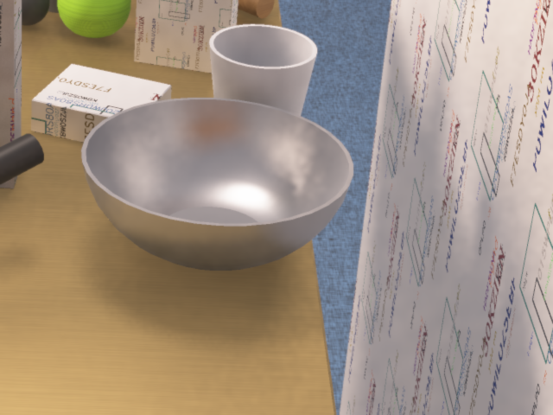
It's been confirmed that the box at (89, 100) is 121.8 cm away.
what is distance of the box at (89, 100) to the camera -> 121.8 cm
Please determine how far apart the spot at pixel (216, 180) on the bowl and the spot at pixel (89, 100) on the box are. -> 13.4 cm
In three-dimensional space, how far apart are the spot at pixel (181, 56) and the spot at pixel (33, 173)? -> 22.4 cm
